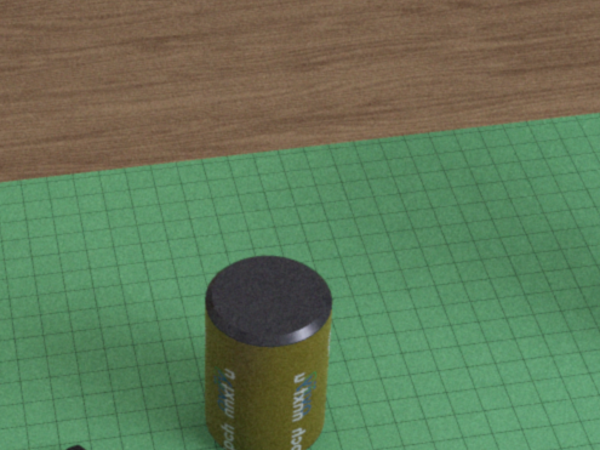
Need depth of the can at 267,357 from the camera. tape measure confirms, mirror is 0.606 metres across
That's 0.98 metres.
